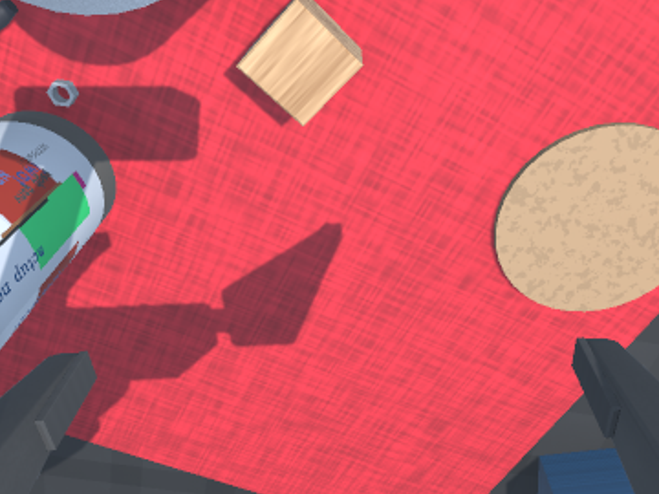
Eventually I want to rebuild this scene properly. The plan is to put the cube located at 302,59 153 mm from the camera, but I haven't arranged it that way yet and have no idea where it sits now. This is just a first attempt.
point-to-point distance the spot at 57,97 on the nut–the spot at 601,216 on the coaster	248 mm
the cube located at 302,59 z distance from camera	199 mm
